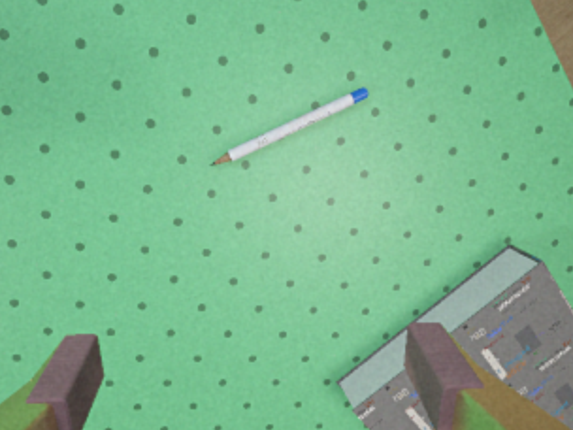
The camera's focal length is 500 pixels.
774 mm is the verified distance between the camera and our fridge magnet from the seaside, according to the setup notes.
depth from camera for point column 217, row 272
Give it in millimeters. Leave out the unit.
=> 329
